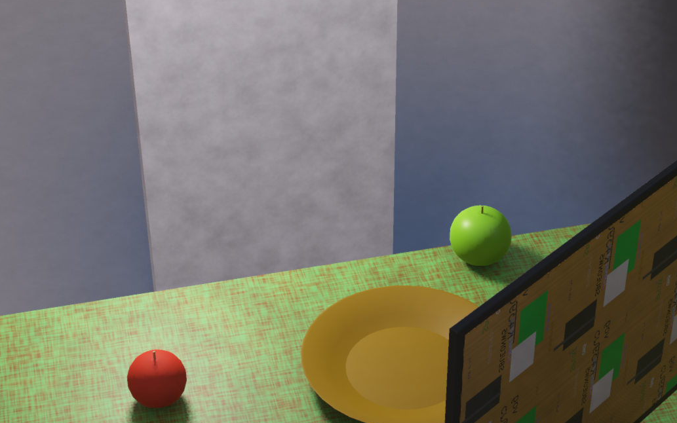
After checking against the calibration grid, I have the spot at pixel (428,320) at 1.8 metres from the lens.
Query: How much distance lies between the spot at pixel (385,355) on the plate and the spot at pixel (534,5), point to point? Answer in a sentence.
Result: It comes to 2.75 metres.
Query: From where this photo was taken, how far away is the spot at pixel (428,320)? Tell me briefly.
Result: 1.8 metres.
